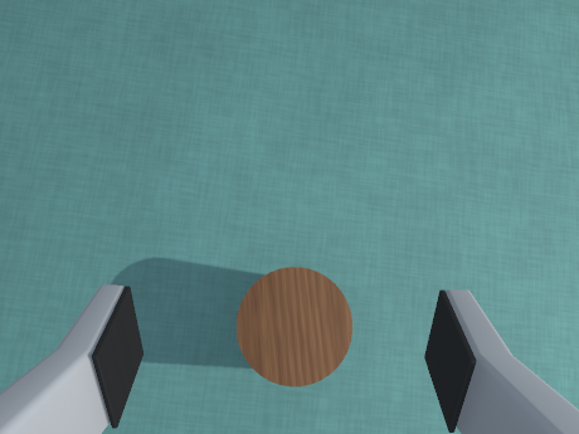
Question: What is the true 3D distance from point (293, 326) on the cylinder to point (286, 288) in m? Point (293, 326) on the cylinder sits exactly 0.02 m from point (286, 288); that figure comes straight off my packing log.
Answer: 0.02 m

